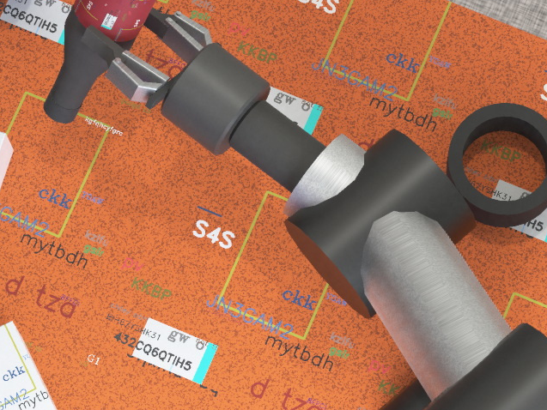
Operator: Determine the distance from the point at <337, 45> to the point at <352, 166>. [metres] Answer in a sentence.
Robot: Measured point to point, the point at <337, 45> and the point at <352, 166> are 0.24 meters apart.
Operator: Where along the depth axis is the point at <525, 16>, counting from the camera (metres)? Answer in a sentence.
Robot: The point at <525, 16> has a depth from the camera of 3.17 meters.
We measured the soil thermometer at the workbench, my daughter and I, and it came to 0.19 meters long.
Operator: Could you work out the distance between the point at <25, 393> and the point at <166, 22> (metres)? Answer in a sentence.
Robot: The point at <25, 393> and the point at <166, 22> are 0.34 meters apart.
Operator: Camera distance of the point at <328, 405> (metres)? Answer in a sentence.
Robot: Along the camera's viewing axis, the point at <328, 405> is 2.4 meters out.
